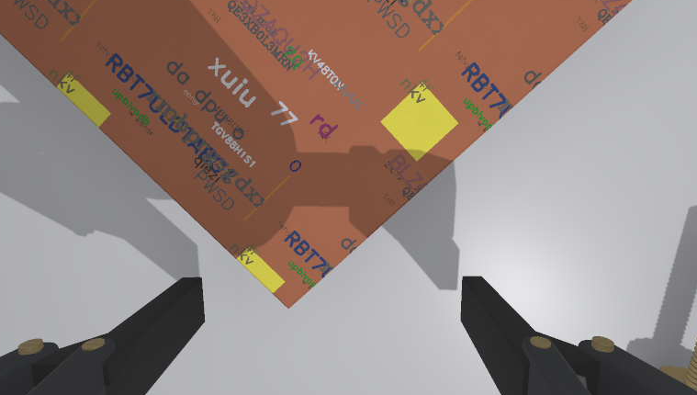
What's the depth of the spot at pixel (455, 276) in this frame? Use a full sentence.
The distance from the camera to the spot at pixel (455, 276) is 15.3 centimeters.
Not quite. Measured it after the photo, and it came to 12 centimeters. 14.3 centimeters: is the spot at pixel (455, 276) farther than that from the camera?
no
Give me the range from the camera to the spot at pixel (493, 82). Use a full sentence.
The spot at pixel (493, 82) has a depth from the camera of 8.7 centimeters.
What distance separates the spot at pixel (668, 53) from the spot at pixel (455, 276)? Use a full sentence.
The straight-line distance between the spot at pixel (668, 53) and the spot at pixel (455, 276) is 8.9 centimeters.
